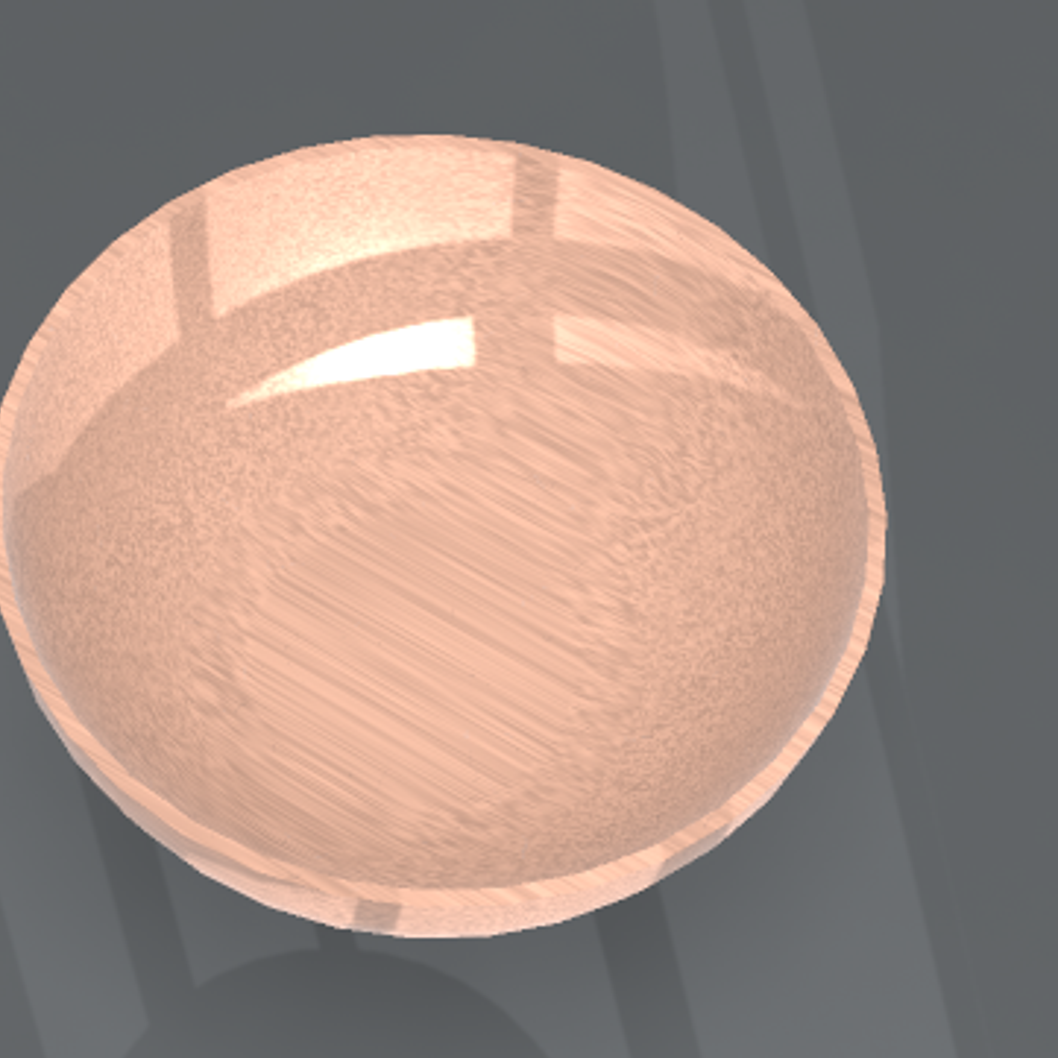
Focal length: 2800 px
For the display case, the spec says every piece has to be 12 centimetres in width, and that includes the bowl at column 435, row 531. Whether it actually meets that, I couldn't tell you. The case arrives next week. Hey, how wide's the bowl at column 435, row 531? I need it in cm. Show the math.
Distance from the camera ≈ 49.3 cm
Endpoints: (33, 692), (841, 369)
Span in the image = √((841 − 33)² + (692 − 369)²) = 870 px
Actual span = distance from the camera × span in the image / focal length = 49.3 × 870 / 2800 = 15.3 cm
